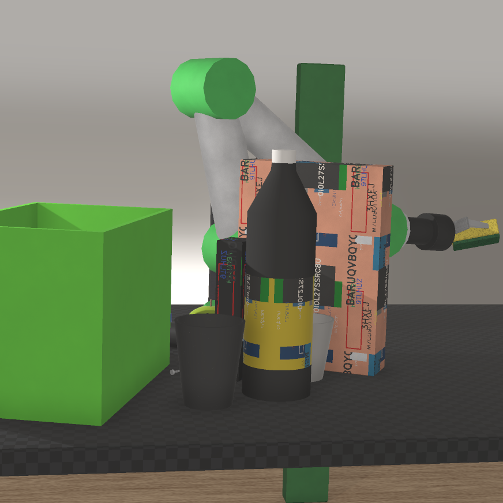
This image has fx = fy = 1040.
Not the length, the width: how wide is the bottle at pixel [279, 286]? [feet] around 0.3 feet
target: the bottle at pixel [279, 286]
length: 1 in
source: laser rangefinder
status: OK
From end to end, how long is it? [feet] It looks closer to 1 foot, so I'd double-check that 1 in.
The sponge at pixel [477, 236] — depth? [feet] around 6.6 feet
